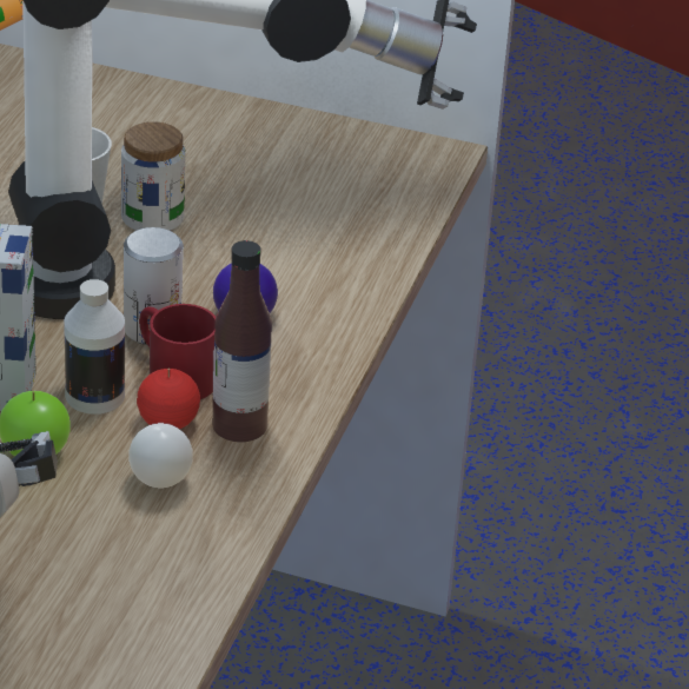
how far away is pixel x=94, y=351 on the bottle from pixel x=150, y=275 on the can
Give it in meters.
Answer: 0.13
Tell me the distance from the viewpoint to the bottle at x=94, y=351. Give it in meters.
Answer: 2.51
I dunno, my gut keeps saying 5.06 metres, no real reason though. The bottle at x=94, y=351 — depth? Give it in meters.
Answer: 2.51
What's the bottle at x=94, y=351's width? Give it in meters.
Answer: 0.06
